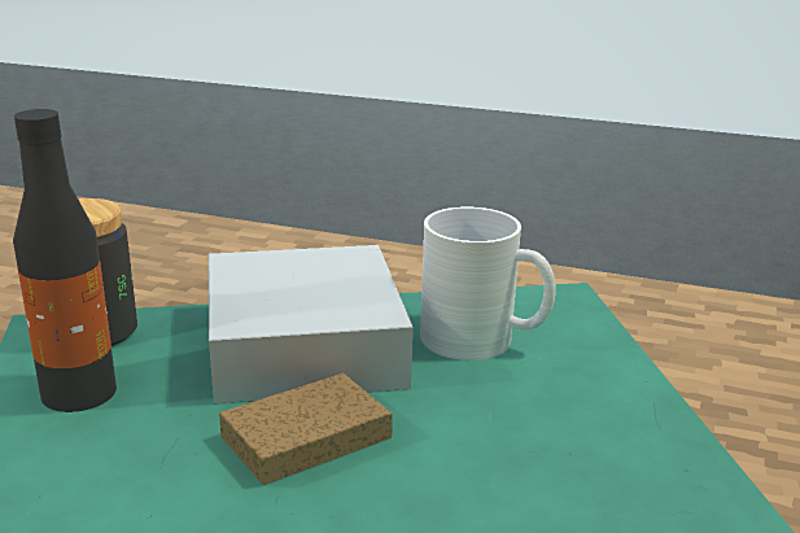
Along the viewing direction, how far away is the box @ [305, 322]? About 74.9 cm from the camera.
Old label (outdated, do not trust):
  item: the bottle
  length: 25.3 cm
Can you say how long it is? Probably 23.5 cm.
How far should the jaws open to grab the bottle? Approximately 5.8 cm.
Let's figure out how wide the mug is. That'd be about 11.2 cm.
